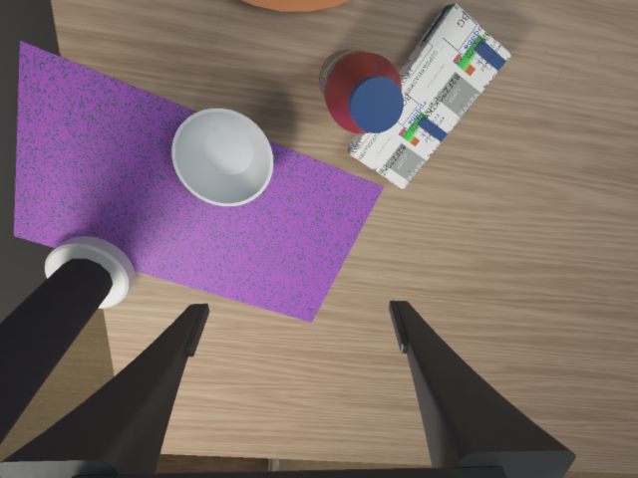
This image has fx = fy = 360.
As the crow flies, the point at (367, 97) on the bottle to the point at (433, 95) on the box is 15.6 cm.
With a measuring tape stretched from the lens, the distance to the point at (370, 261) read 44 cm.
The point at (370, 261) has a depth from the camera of 44 cm.
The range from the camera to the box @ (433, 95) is 32.5 cm.
